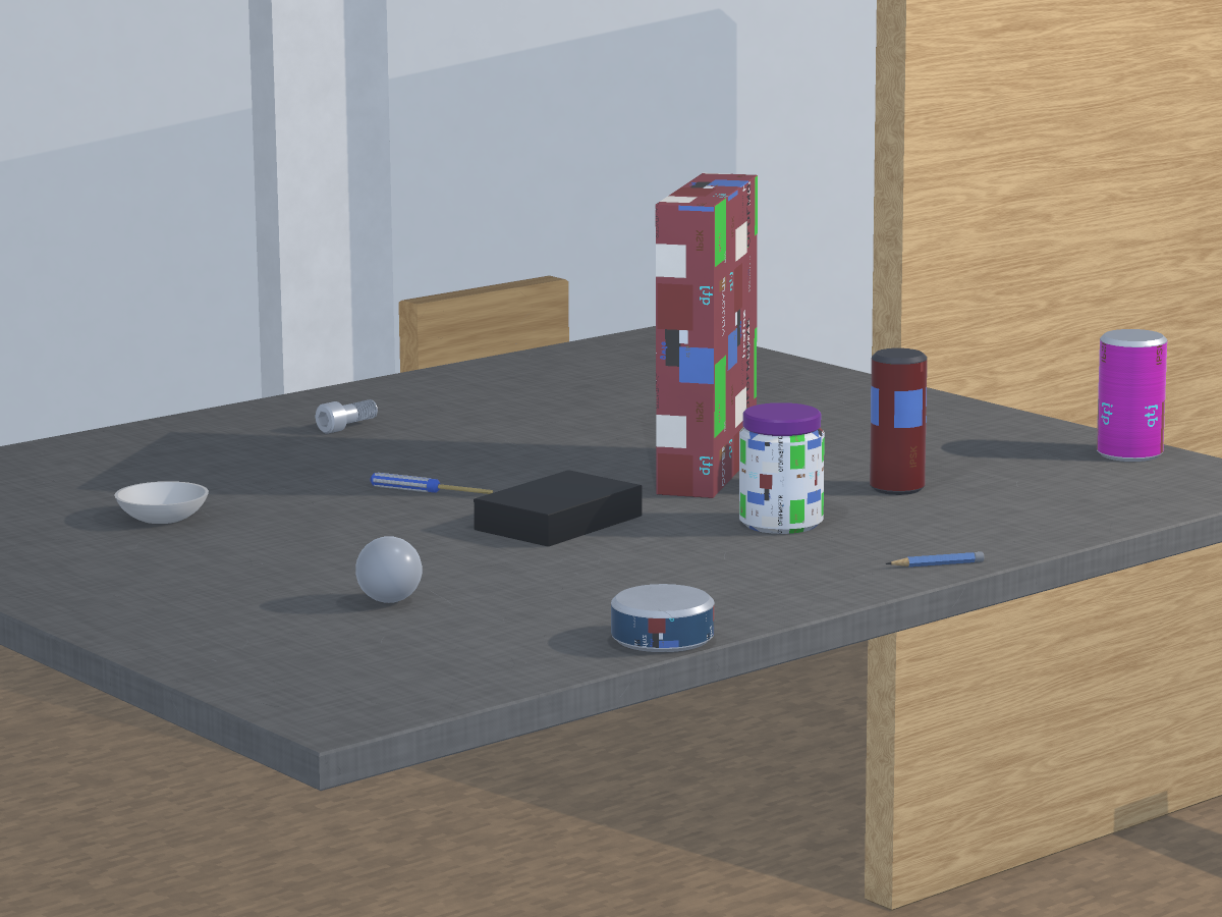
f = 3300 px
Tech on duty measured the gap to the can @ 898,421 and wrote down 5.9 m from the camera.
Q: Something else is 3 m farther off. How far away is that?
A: 8.9 m.
